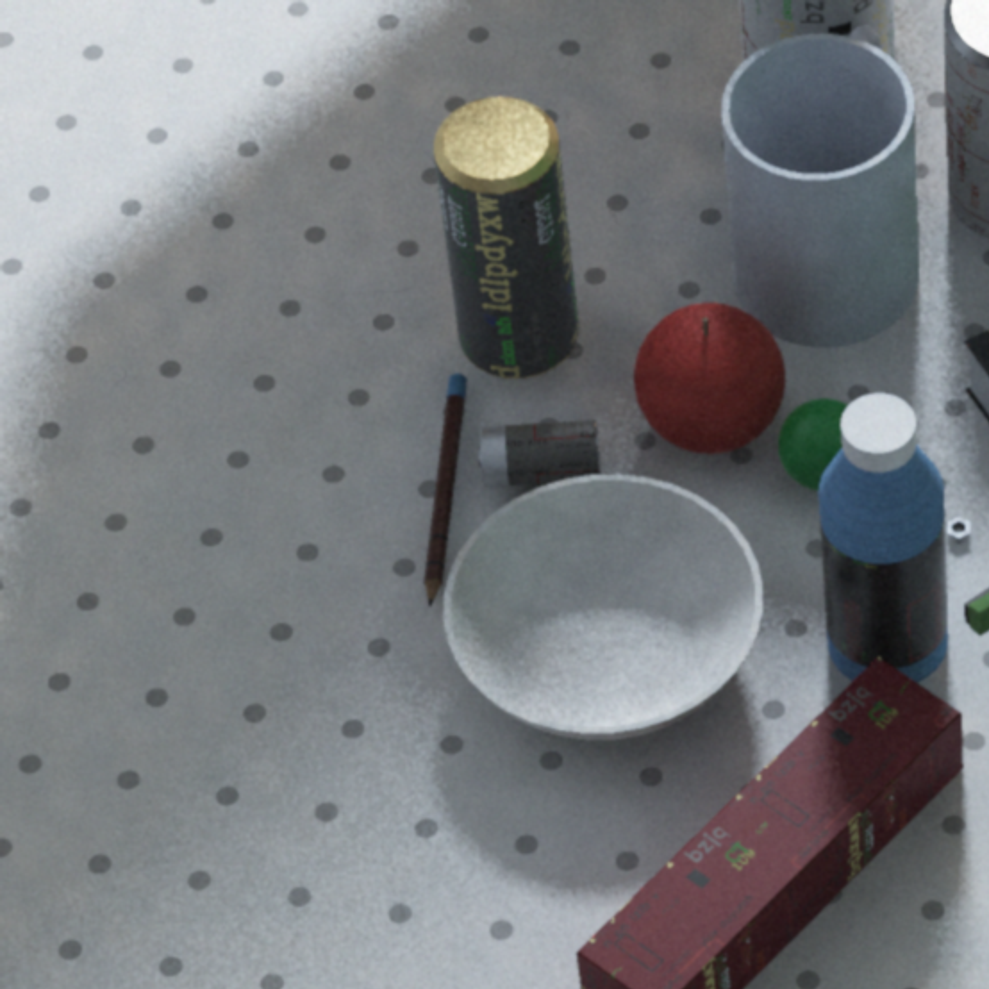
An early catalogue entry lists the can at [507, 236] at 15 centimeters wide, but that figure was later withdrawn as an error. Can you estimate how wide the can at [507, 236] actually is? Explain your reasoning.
Depth ≈ 251.4 cm
Endpoints: (447, 244), (568, 231)
Apparent size = √((568 - 447)² + (244 - 231)²) = 122 px
Focal length ≈ 5910 px
True size = depth · apparent size / focal length = 251.4 · 122 / 5910 = 5.2 cm
